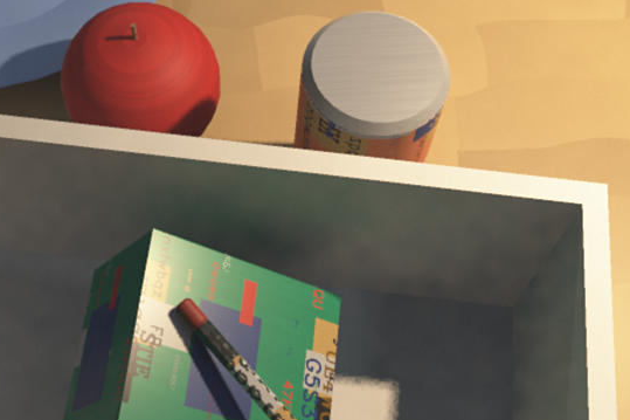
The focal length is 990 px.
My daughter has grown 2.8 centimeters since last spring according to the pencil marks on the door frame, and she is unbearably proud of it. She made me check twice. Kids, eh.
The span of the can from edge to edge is 6.4 centimeters.
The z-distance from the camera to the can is 42.9 centimeters.
